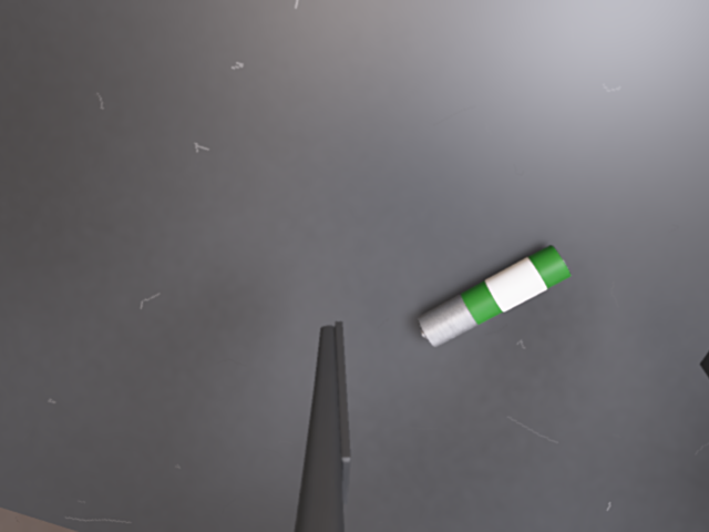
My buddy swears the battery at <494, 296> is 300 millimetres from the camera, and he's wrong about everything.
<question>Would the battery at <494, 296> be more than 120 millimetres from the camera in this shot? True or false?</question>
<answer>True</answer>
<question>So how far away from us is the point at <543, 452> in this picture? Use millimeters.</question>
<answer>Around 190 millimetres.</answer>
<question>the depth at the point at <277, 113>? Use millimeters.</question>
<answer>Roughly 158 millimetres.</answer>
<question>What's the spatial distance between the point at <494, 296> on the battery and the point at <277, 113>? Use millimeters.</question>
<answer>81 millimetres or so.</answer>
